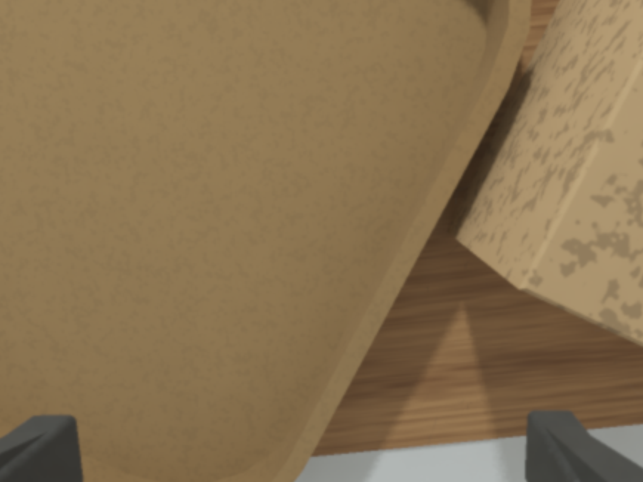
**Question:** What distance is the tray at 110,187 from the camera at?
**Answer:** Maybe 198 mm.

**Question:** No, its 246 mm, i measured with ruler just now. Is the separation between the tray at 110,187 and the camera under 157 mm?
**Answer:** No.

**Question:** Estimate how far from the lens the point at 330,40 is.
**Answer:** The depth is 231 mm.

